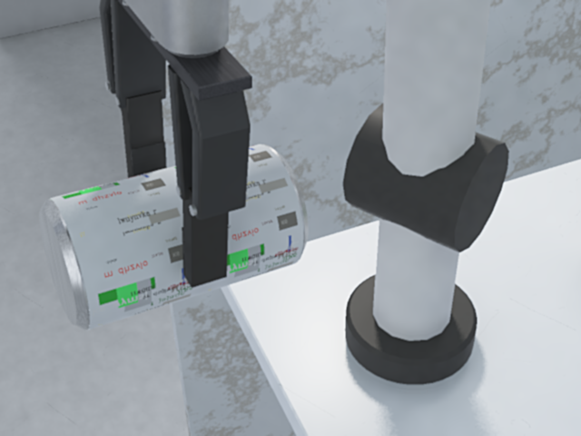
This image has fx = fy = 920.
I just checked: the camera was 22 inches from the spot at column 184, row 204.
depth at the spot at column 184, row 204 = 22 inches
